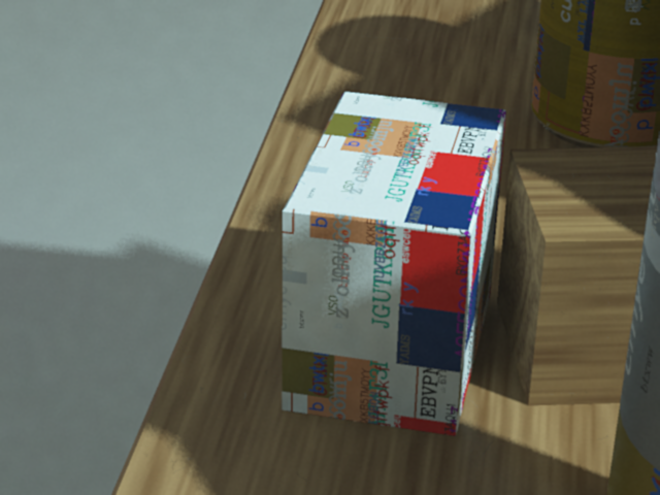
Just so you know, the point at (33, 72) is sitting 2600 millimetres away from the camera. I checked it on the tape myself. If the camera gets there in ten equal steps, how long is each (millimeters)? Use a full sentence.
It works out to 260 millimetres.

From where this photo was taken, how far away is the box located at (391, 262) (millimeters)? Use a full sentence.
The distance between the lens and the box located at (391, 262) is 401 millimetres.

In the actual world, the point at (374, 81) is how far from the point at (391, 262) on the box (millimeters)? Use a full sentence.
Taking depth into account, the point at (391, 262) on the box and the point at (374, 81) are 243 millimetres apart.

